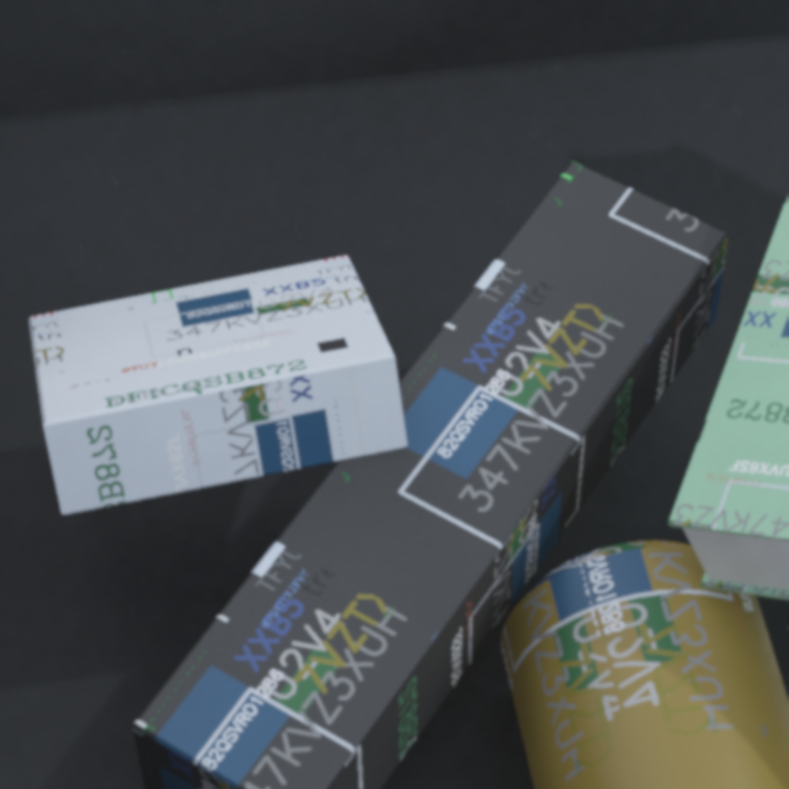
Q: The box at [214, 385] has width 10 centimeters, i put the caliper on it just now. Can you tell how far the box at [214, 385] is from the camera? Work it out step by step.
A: True size: about 10.0 cm, as given
Edges: (43, 416), (388, 348)
Apparent size = sqrt((388 - 43)^2 + (416 - 348)^2) = 352 px
Focal length: about 2620 px
Distance from the camera = focal length * true size / apparent size = 2620 * 10.0 / 352 = 74.4 cm
